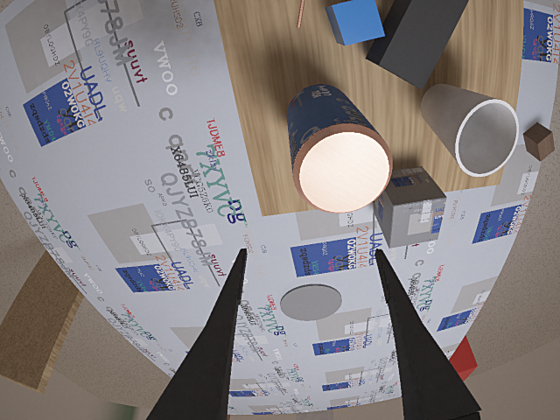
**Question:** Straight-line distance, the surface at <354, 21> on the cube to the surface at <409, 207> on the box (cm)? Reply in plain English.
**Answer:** The distance from the surface at <354, 21> on the cube to the surface at <409, 207> on the box is 17.8 cm.

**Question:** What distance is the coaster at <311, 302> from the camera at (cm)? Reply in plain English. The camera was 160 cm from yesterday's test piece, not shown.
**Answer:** Seen from the camera, the coaster at <311, 302> lies at a depth of 45.4 cm.

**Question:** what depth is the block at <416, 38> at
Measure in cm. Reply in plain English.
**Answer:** Measured from the camera, the block at <416, 38> is 19.2 cm away.

